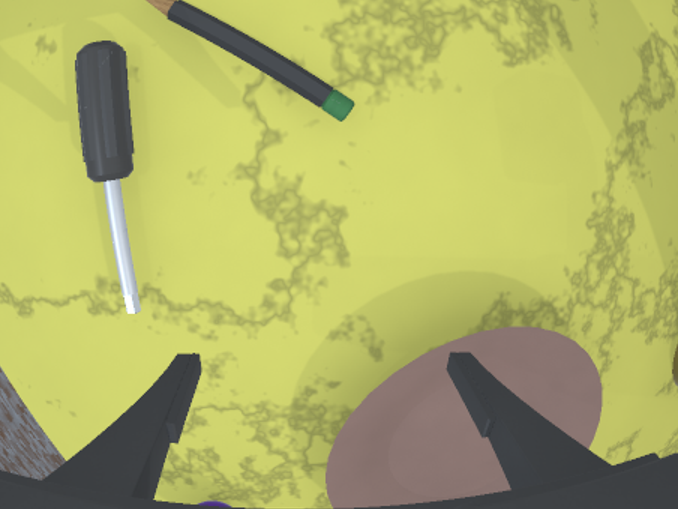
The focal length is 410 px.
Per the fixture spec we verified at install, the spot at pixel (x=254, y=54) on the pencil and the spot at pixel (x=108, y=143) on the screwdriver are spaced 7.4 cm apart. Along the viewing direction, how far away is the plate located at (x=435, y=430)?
23.4 cm from the camera.

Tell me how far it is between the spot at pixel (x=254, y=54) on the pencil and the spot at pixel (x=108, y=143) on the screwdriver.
7.4 cm, as you mentioned.

